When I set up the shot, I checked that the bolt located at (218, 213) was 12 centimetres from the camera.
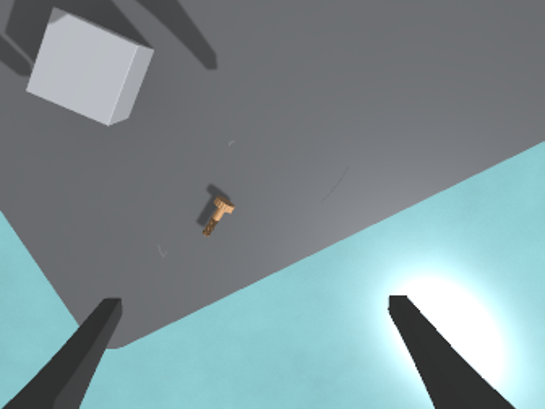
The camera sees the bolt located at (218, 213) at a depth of 12 centimetres.
